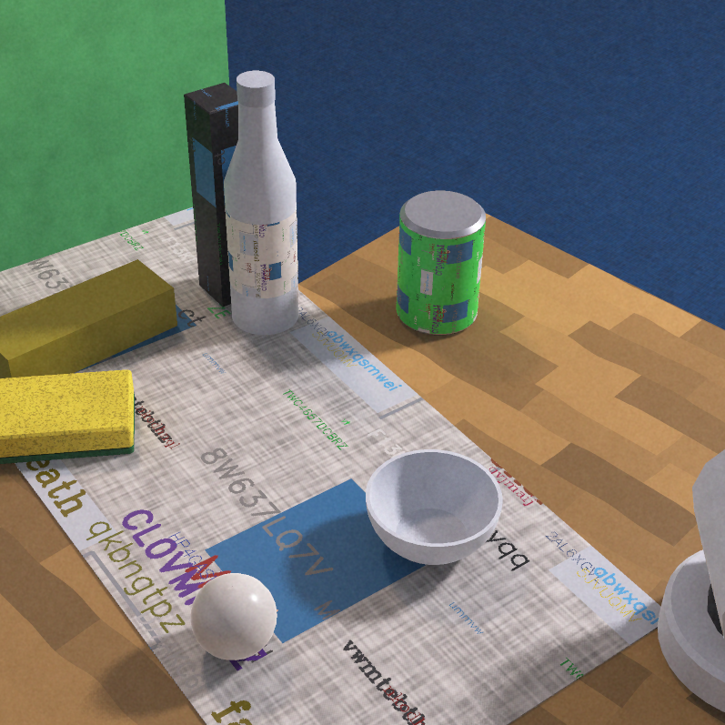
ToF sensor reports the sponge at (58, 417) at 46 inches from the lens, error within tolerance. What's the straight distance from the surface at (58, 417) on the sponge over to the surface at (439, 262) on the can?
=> 15.7 inches
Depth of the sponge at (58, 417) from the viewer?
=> 46 inches
